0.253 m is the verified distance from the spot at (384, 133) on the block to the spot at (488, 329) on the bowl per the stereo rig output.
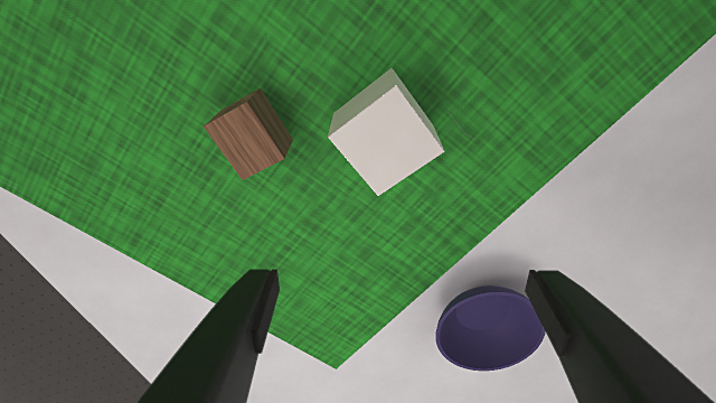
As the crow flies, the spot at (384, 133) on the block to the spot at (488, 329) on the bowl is 0.253 m.
